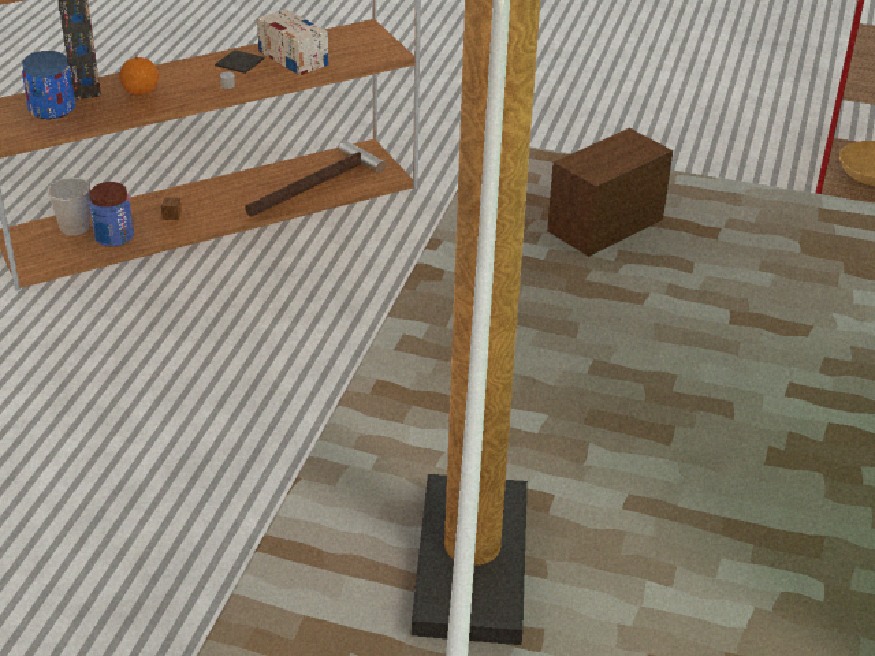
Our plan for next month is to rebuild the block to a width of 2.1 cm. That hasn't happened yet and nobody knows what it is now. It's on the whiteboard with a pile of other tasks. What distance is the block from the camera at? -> 91.1 cm.
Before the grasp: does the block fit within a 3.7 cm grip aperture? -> No.
